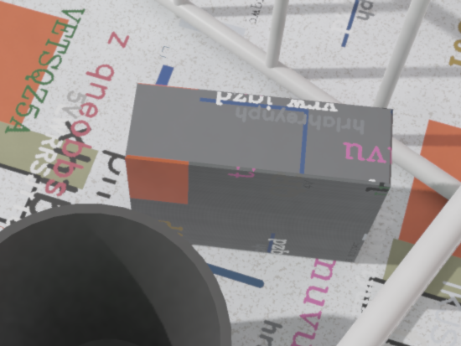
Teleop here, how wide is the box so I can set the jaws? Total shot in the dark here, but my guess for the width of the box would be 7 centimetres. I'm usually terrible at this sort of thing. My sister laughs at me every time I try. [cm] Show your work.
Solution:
Distance from the camera ~ 29.6 cm
Edge pixels: (125, 160), (389, 187)
Span in the image = sqrt((389 - 125)**2 + (187 - 160)**2) = 265 px
Focal length ~ 930 px
Real span = distance from the camera * span in the image / focal length = 29.6 * 265 / 930 = 8.4 cm
